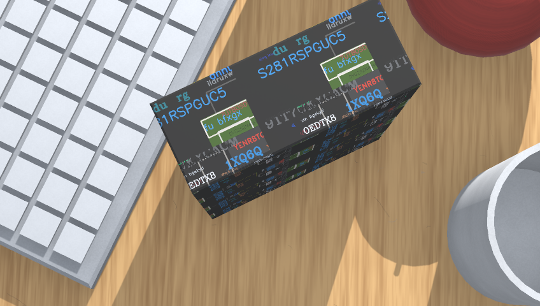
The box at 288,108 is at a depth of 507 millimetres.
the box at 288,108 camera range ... 507 millimetres.
